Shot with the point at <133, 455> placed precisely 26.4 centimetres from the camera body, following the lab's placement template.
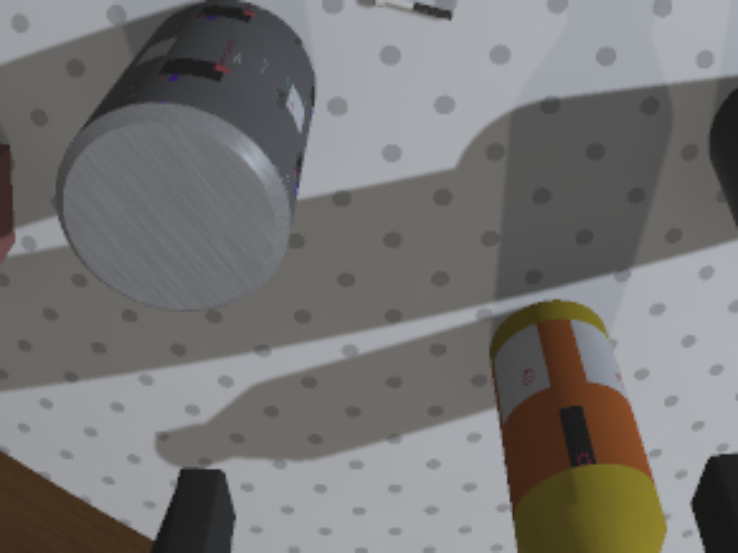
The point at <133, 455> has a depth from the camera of 26.4 centimetres.
